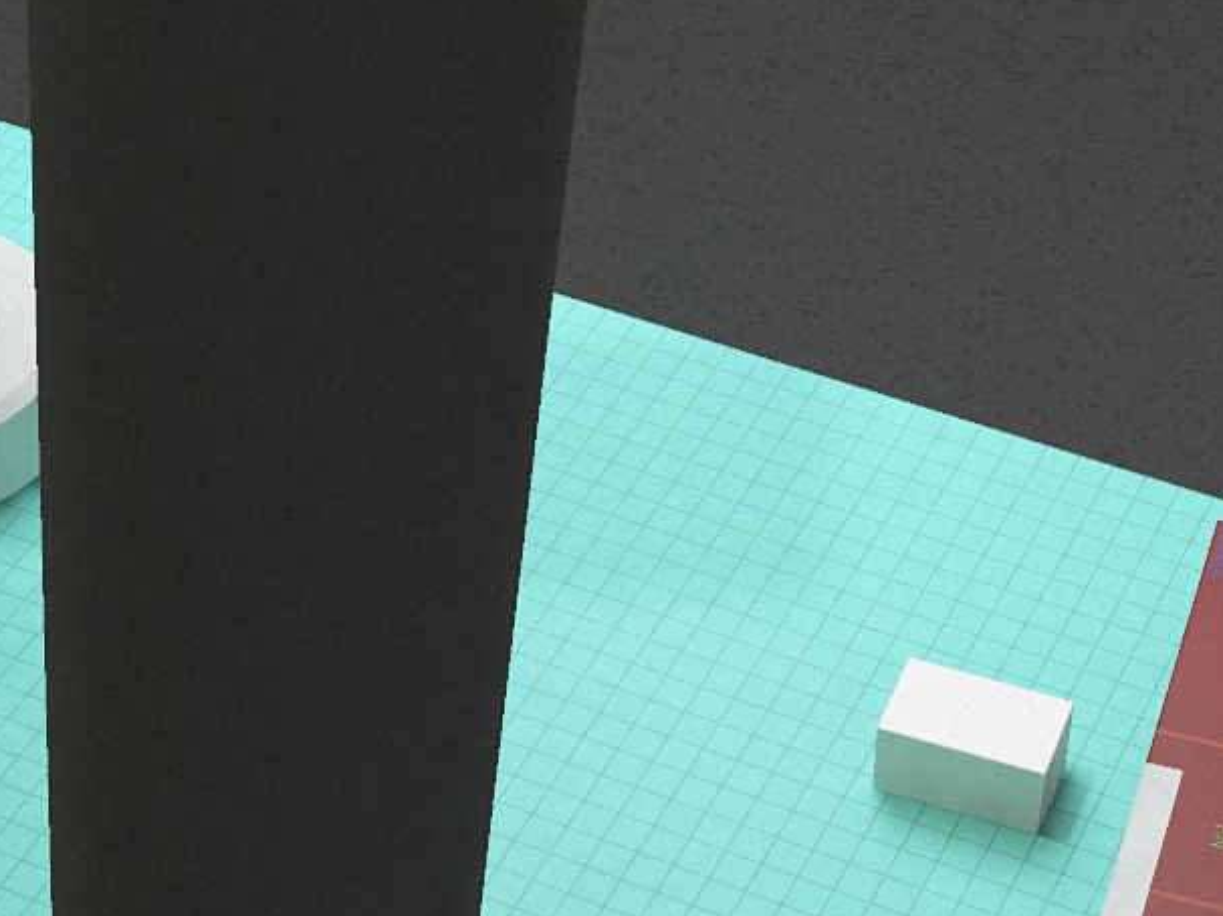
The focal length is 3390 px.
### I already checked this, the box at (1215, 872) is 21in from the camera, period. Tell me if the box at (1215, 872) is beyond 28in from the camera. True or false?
false

